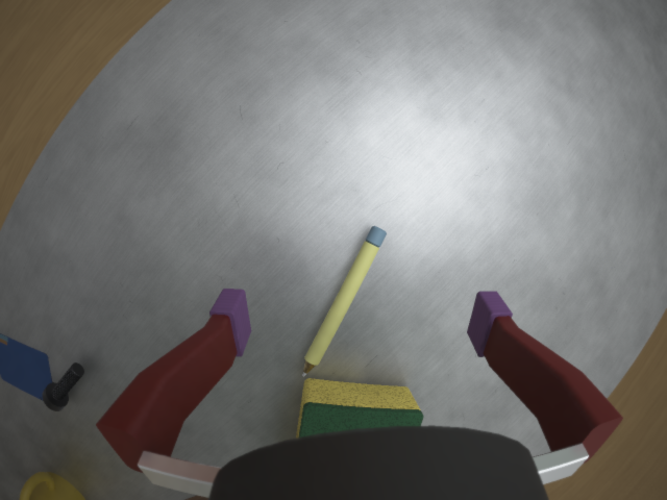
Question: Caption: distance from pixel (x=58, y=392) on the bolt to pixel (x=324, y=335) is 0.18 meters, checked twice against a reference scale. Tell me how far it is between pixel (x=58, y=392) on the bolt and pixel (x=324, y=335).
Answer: 0.18 meters.

